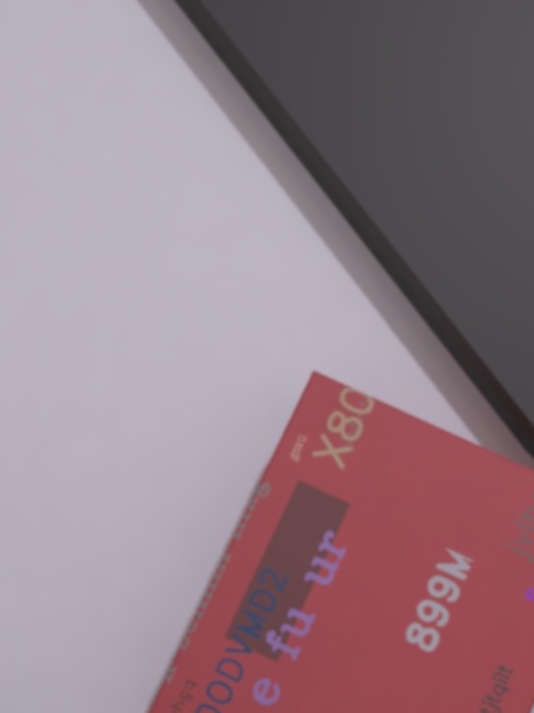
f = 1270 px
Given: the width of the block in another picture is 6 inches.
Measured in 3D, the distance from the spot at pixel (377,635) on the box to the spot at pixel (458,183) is 4 inches.
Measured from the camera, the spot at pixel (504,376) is 11 inches away.
